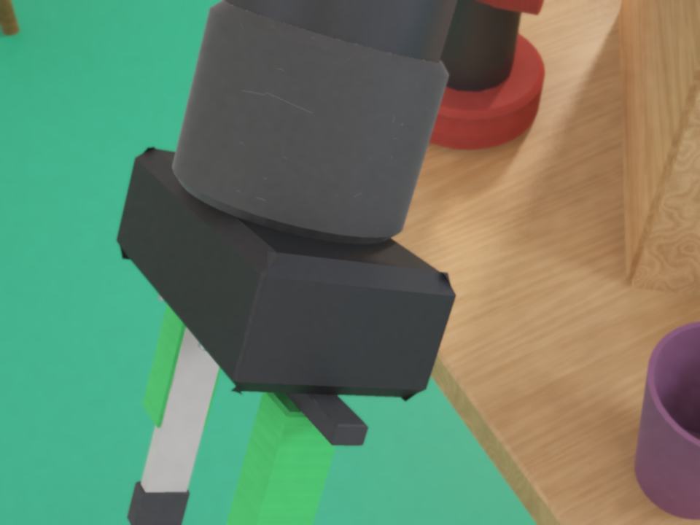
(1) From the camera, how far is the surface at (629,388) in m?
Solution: About 0.587 meters.
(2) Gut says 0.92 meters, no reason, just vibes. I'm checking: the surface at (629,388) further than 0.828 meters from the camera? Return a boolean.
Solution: False
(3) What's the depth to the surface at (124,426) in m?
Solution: About 1.271 meters.
